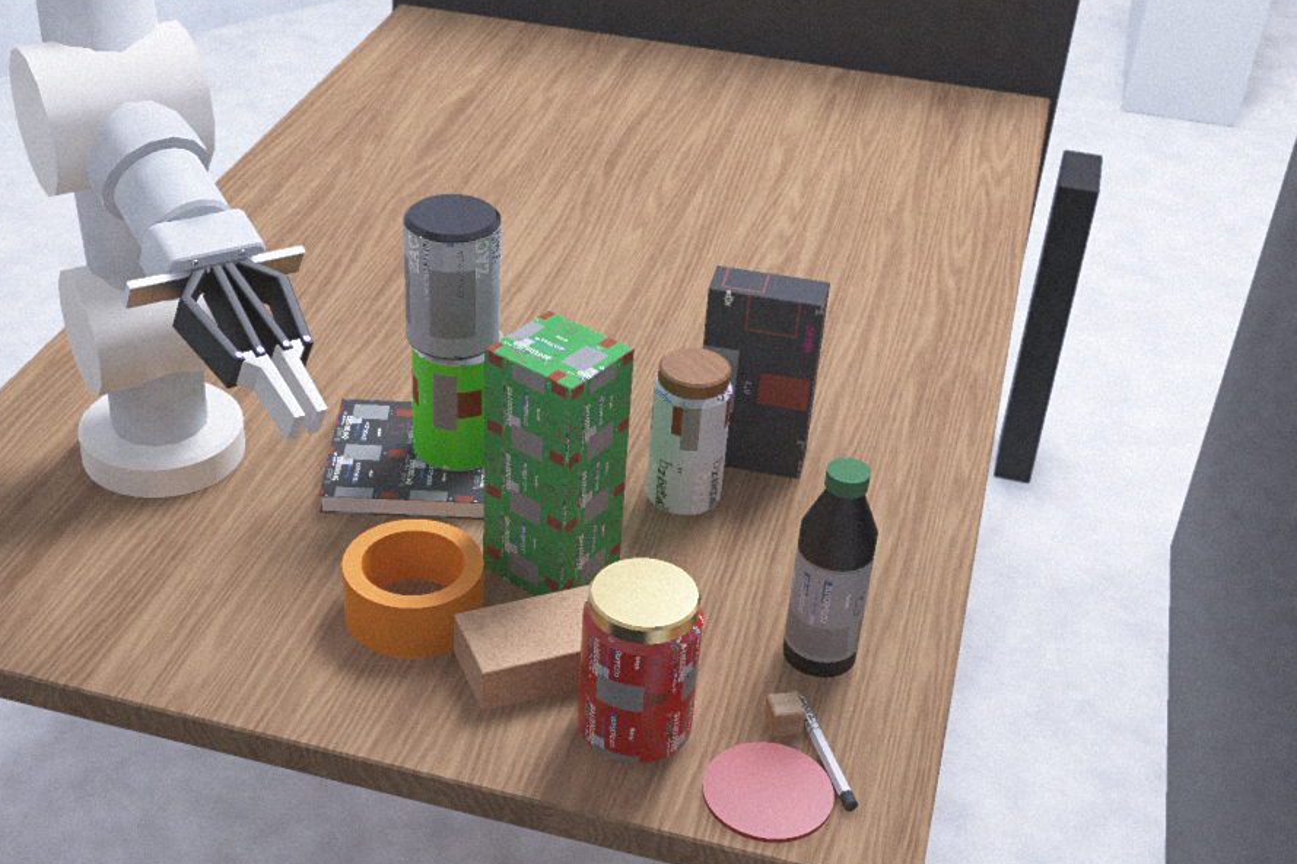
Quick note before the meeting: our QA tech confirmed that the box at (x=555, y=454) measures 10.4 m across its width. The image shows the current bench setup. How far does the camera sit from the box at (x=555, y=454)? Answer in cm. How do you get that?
10.4 m can't be right, so I'll go by the picture.
Physical size ≈ 10.4 cm
Edges: (485, 453), (626, 454)
Size in pixels = sqrt((626 - 485)^2 + (454 - 453)^2) = 141 px
Focal length ≈ 1720 px
Depth = focal length * physical size / size in pixels = 1720 * 10.4 / 141 = 126.9 cm
